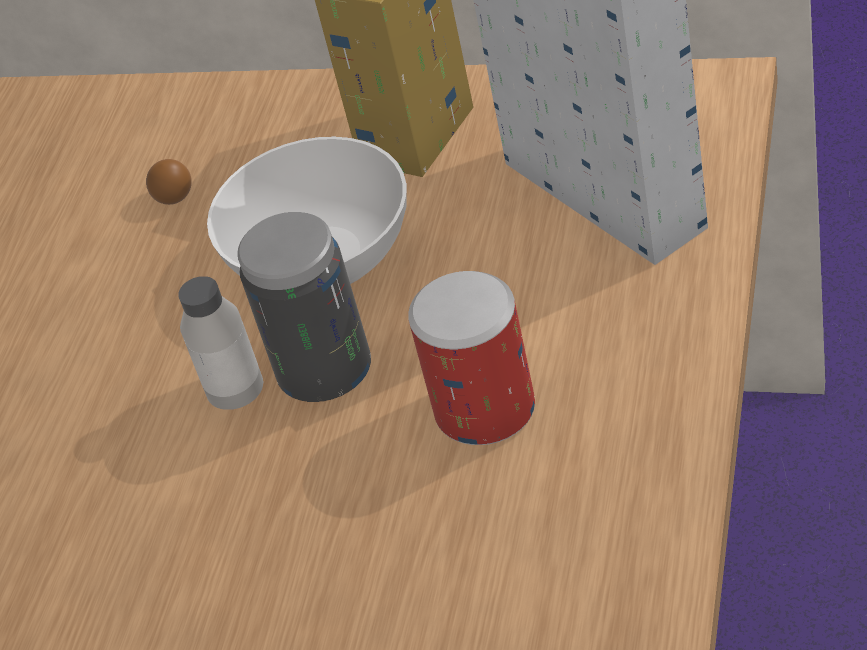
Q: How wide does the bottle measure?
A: About 44 mm.
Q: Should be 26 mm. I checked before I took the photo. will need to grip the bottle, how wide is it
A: 26 mm.
